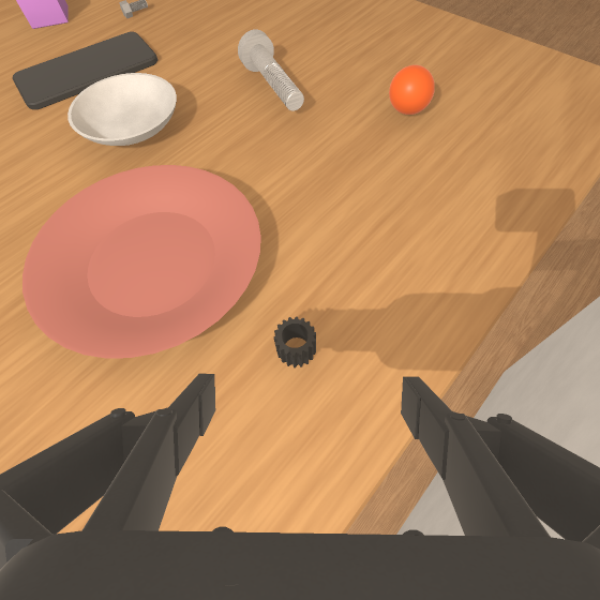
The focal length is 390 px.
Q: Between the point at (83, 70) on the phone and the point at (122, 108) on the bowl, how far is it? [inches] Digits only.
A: 3.4
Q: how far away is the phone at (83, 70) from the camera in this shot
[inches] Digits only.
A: 17.4
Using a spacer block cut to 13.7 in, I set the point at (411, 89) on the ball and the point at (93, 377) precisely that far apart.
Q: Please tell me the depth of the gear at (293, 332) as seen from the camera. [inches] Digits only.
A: 10.4
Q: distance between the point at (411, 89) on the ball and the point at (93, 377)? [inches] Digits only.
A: 13.7
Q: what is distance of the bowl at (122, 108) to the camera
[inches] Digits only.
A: 15.6
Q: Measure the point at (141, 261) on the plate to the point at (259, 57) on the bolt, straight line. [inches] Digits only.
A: 9.7
